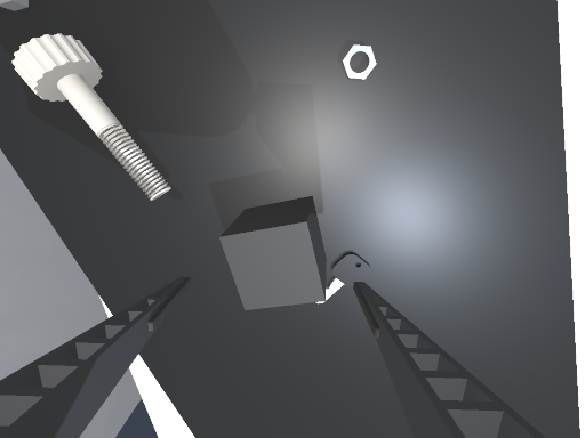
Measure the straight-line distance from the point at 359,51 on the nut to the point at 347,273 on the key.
~14.3 cm
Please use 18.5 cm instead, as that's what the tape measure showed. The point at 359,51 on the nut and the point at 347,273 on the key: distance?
From what you told me, 18.5 cm.
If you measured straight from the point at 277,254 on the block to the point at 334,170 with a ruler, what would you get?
It comes to 9.1 cm.
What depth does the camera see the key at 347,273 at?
The camera is 26.2 cm from the key at 347,273.
